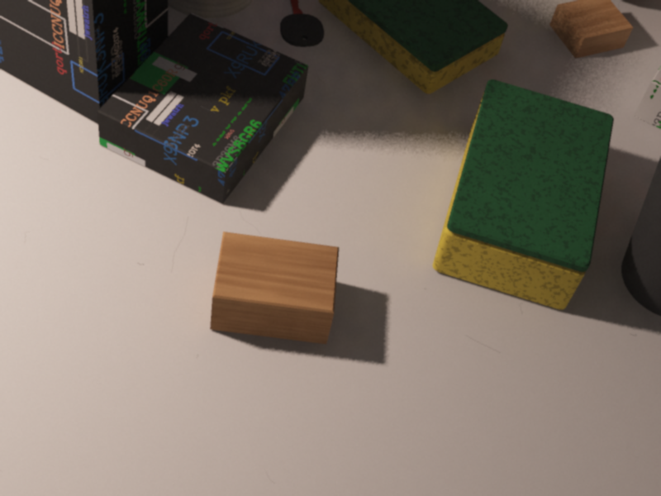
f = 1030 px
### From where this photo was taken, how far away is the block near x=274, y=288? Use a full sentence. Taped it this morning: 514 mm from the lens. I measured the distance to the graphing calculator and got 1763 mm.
The block near x=274, y=288 is at a depth of 514 mm.

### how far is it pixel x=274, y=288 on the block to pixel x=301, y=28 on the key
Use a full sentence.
The vector from pixel x=274, y=288 on the block to pixel x=301, y=28 on the key has a length of 227 mm.

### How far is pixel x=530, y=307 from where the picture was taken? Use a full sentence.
Pixel x=530, y=307 has a depth from the camera of 567 mm.

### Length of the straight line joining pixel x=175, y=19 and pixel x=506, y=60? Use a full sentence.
The straight-line distance between pixel x=175, y=19 and pixel x=506, y=60 is 219 mm.

